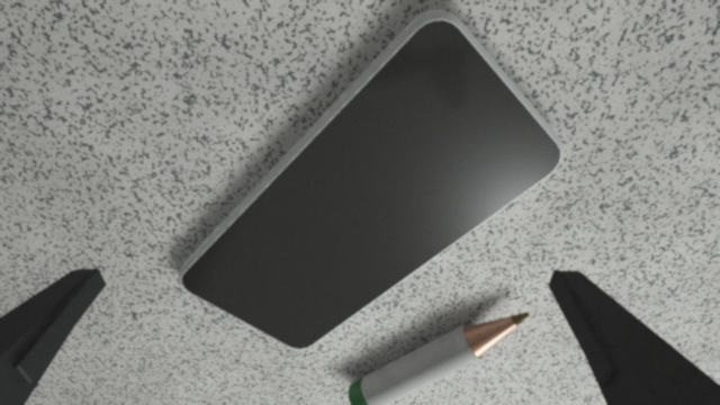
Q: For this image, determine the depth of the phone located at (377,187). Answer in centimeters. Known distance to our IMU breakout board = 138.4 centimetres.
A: 14.8 centimetres.
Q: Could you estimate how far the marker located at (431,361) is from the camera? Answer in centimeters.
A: 19.7 centimetres.
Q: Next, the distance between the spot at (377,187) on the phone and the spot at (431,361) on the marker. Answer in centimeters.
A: 10.2 centimetres.
